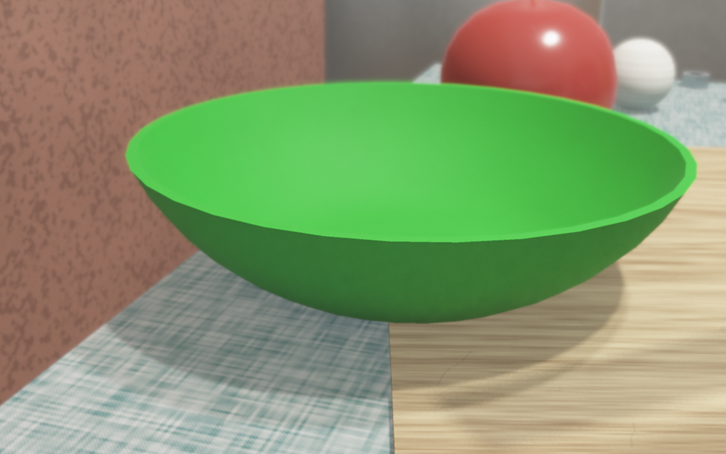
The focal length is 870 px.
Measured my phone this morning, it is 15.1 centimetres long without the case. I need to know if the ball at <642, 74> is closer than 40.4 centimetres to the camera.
no
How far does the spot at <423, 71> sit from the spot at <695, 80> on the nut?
I'd say 136.4 centimetres.
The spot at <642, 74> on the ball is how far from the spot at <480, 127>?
Looks like 18.6 centimetres.
